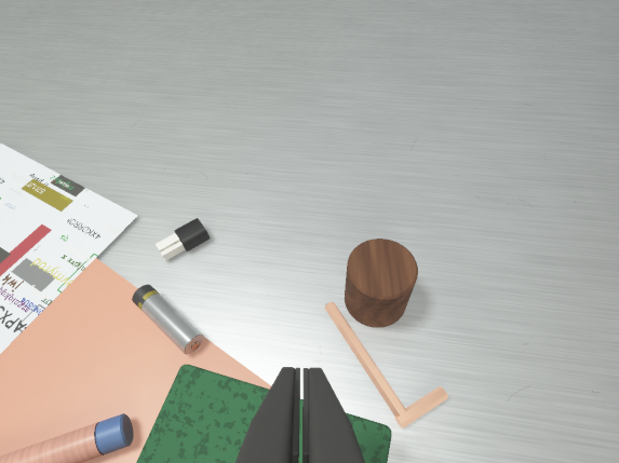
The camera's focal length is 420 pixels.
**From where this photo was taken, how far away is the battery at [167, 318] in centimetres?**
23.8

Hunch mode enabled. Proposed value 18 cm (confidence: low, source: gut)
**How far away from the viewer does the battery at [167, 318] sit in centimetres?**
23.8

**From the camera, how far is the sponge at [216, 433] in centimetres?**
18.2

